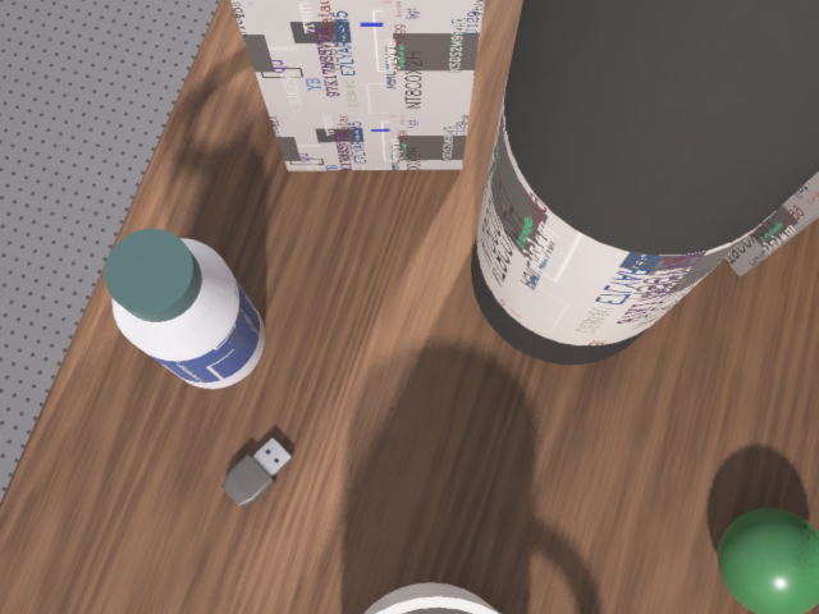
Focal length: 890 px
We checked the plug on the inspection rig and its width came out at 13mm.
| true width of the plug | 13mm. |
